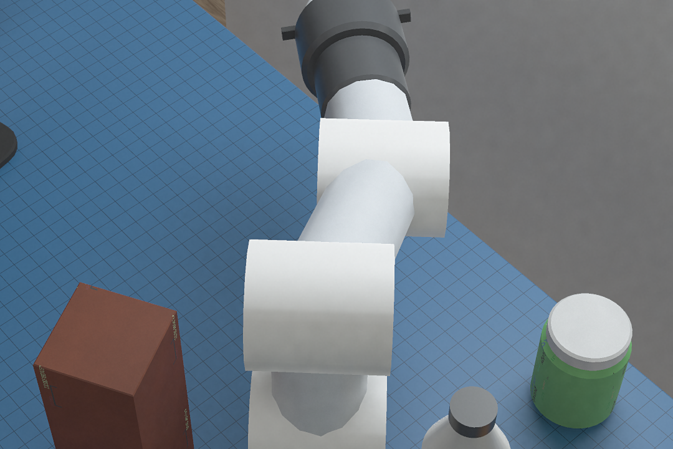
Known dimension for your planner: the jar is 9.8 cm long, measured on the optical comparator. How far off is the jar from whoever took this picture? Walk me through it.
True span ≈ 9.8 cm (your figure)
Endpoints: (562, 425), (599, 295)
Span in the image = sqrt((599 - 562)^2 + (425 - 295)^2) = 135 px
Focal length ≈ 1450 px
Depth = focal length * true span / span in the image = 1450 * 9.8 / 135 = 105.3 cm
